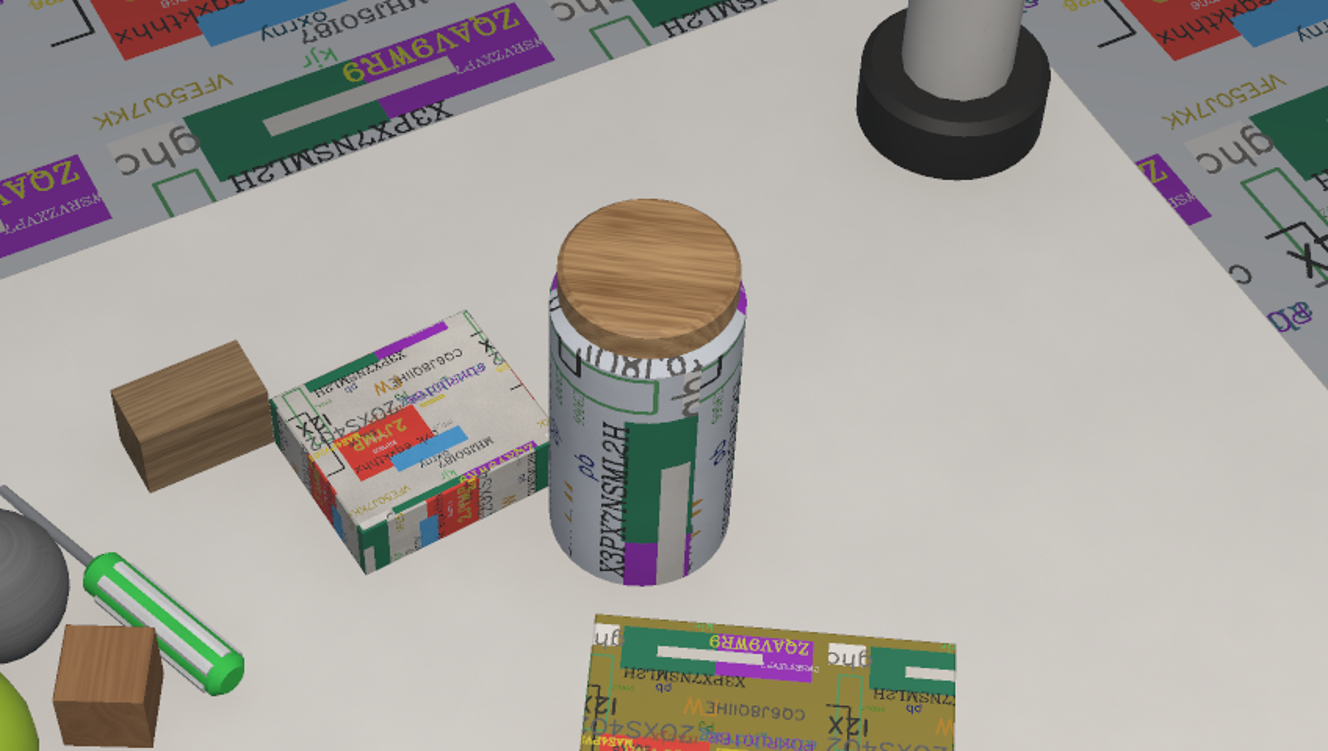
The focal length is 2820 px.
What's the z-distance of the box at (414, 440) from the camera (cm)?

106.8 centimeters

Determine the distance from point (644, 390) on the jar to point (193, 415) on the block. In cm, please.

20.1 centimeters

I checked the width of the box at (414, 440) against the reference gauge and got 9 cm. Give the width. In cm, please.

9 centimeters

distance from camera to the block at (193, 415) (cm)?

106 centimeters

